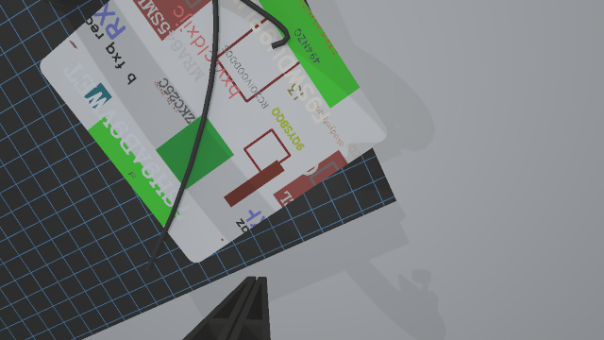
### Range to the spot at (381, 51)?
Approx. 99.8 cm.

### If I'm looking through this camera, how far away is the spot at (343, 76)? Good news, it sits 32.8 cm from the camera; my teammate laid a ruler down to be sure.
32.8 cm.

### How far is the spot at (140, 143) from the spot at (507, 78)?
Approx. 119.3 cm.

